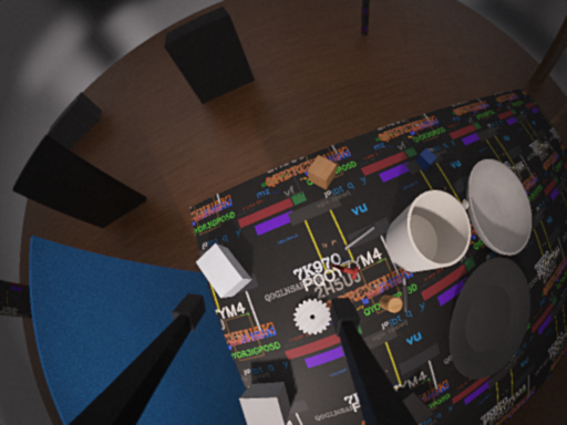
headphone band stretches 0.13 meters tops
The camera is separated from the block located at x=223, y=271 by 0.283 meters.
